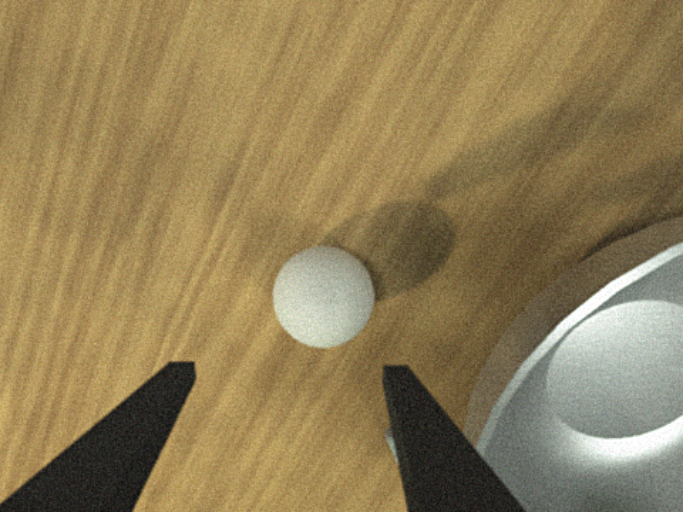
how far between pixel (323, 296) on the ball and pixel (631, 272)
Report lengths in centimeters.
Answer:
Roughly 8.7 centimeters
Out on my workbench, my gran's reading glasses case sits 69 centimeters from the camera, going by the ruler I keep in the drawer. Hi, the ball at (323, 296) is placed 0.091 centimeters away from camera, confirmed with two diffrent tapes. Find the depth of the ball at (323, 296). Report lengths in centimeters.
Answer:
It looks closer to 13.1 centimeters, so I'd double-check that 0.091 centimeters.
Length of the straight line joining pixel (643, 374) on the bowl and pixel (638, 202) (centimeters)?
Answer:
Roughly 8.1 centimeters
